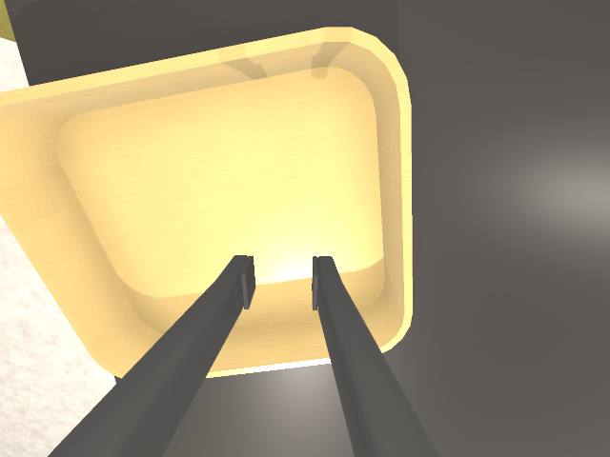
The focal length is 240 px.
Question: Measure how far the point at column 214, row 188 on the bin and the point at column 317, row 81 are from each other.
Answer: 4.7 inches

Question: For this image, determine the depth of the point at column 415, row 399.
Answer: 12.4 inches

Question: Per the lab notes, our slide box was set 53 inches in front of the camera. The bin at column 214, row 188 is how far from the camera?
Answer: 8.4 inches

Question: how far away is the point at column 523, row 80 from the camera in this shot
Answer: 7.4 inches

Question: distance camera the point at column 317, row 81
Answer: 7.3 inches

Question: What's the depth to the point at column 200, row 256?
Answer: 9.3 inches

